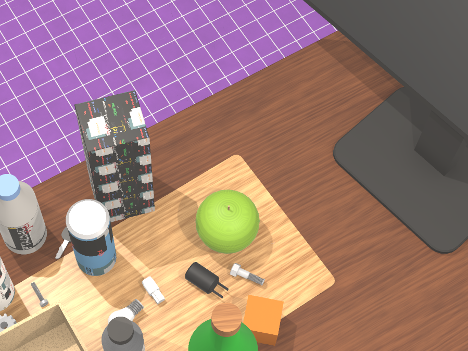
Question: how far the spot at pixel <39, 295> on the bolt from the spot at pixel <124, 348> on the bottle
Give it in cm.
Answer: about 18.4 centimeters

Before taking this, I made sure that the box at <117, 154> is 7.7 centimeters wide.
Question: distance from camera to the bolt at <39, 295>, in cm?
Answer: about 130 centimeters

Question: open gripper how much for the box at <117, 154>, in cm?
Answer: 7.7 centimeters

